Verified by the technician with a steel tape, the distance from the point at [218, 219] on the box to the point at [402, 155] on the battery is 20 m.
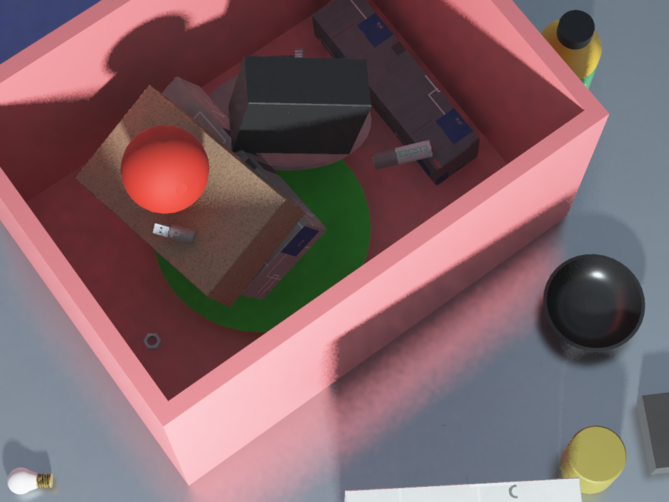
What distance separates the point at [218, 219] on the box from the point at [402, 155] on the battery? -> I think there's been a mix-up: it looks like 20.5 centimeters, not 20 m.
